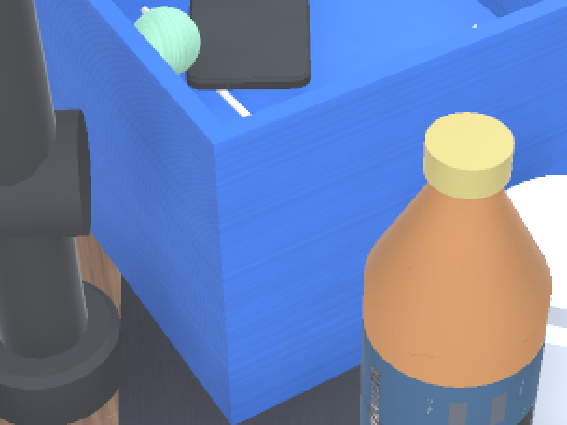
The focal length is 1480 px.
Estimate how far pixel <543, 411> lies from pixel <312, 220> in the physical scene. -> 5 inches
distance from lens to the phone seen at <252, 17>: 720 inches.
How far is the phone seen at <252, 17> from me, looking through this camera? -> Roughly 34.9 inches. The 720 inches figure must have the wrong number or unit.
